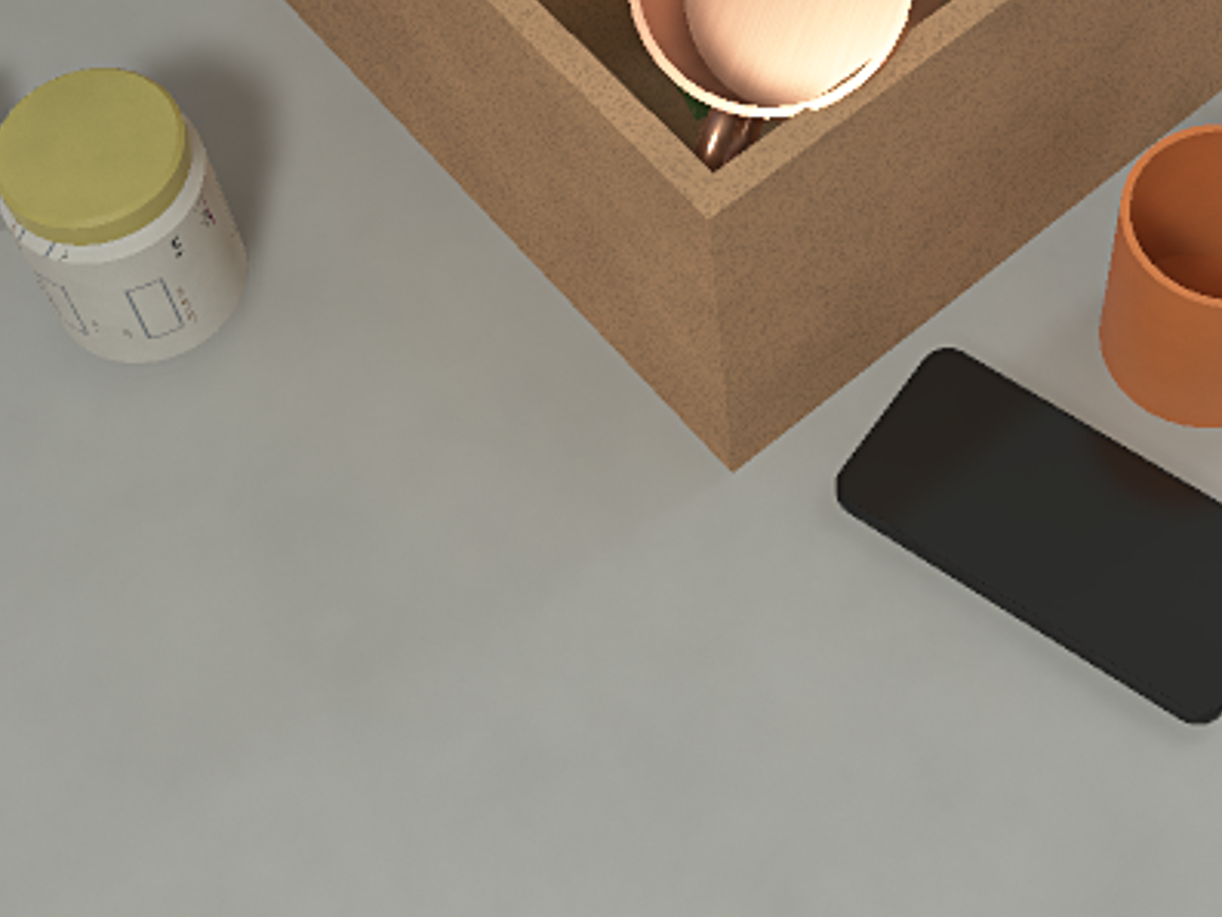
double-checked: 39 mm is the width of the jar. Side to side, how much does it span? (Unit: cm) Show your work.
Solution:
Real size ≈ 3.9 cm (given)
Answer: 3.9 cm
